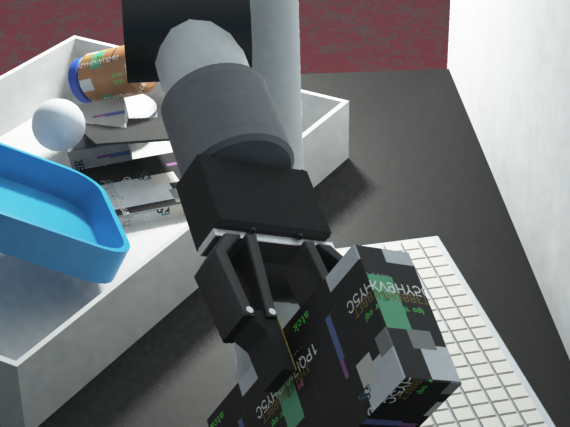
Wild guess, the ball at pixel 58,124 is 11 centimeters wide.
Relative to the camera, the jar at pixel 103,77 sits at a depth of 165.8 centimeters.
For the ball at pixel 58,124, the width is 5.8 centimeters.
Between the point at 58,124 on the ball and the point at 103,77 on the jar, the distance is 12.3 centimeters.
